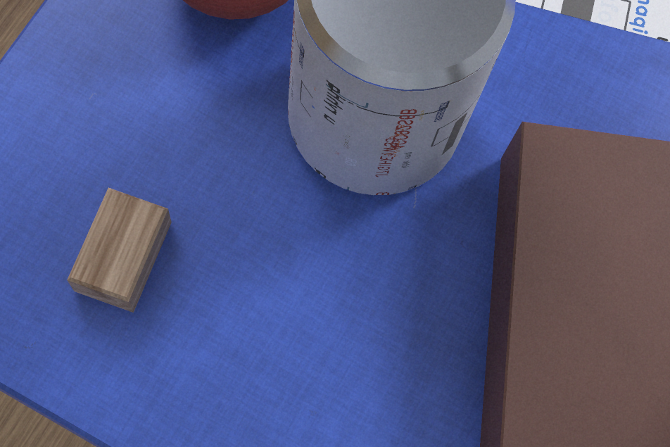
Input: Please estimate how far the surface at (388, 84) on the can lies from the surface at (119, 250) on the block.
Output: around 5.2 in
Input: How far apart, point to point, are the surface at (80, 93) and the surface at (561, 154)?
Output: around 7.9 in
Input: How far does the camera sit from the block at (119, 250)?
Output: around 16.5 in
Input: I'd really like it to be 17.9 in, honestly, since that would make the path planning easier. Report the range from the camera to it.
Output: around 16.5 in
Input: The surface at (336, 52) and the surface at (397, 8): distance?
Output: around 1 in
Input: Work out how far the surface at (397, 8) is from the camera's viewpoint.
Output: around 14.1 in
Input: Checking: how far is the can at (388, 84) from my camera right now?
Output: around 13.8 in
